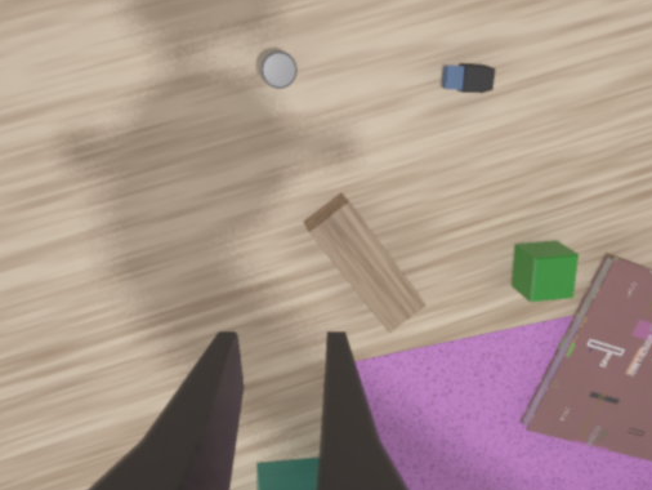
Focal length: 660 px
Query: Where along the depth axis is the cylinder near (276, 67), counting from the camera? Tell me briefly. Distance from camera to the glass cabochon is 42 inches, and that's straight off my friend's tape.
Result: The depth is 12.8 inches.
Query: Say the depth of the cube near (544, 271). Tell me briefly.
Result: The depth is 15.5 inches.
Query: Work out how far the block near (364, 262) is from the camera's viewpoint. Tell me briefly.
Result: 14.9 inches from the camera.
